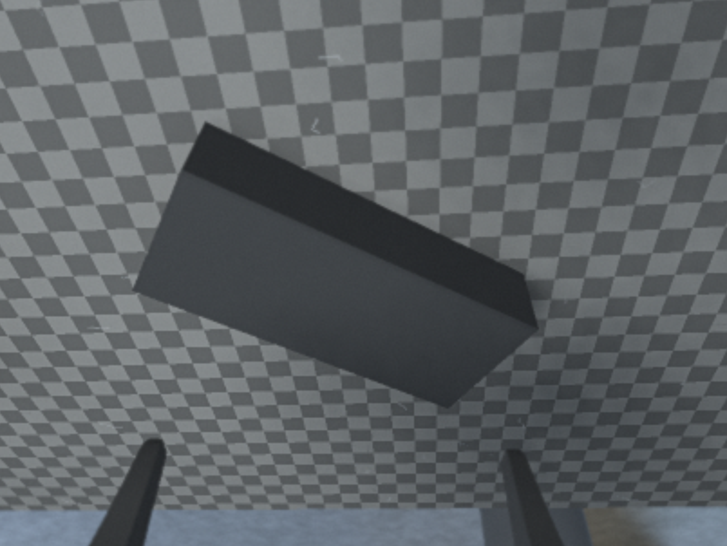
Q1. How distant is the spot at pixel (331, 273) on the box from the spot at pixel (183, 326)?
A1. around 71 millimeters

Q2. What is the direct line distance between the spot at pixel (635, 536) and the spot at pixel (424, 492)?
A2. around 2077 millimeters

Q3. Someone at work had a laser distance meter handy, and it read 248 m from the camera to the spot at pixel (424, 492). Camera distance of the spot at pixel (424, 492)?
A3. That 248 m doesn't fit this picture. I'd estimate 248 millimeters.

